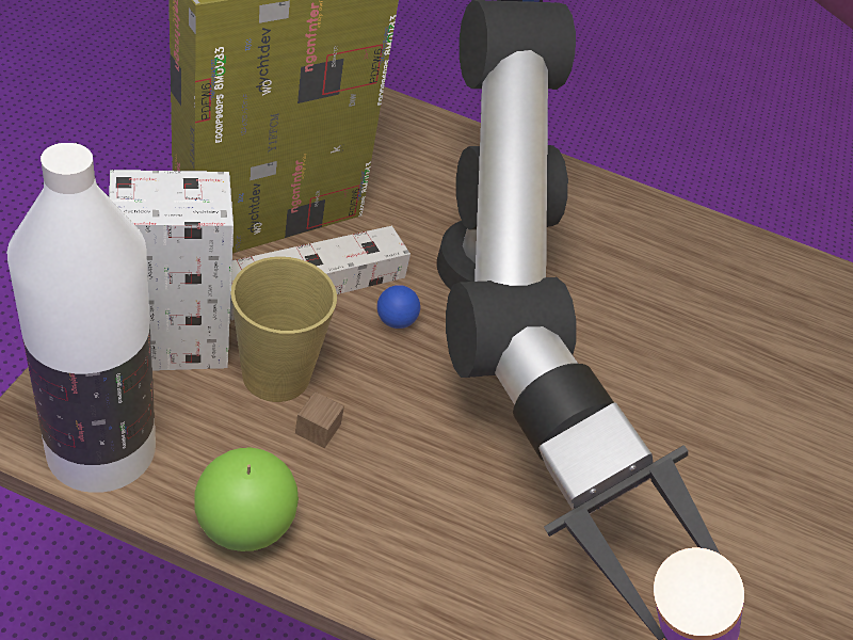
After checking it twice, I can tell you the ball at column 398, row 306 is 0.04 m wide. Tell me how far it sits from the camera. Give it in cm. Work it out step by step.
Actual span = 4.0 cm (from the question)
Edge pixels: (377, 306), (419, 306)
Span in the image = 419 - 377 = 42 px
Focal length ~ 980 px
Depth = focal length * actual span / span in the image = 980 * 4.0 / 42 = 93.3 cm
